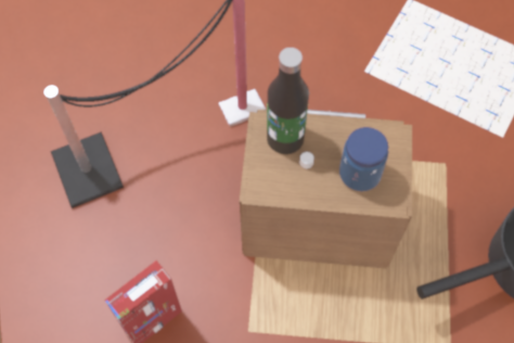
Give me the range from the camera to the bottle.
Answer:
1090mm, roughly.
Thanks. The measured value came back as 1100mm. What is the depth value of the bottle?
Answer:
1100mm from the camera.
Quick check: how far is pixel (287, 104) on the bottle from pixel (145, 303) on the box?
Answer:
380mm
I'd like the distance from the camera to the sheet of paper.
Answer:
1597mm from the camera.
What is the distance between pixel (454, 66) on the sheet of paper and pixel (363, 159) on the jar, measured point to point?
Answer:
566mm
